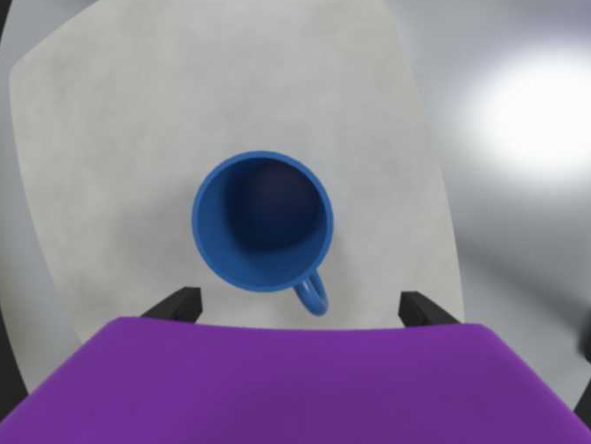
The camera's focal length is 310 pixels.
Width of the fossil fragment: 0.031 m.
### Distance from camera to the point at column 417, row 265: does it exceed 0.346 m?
No

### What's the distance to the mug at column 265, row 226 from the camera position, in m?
About 0.231 m

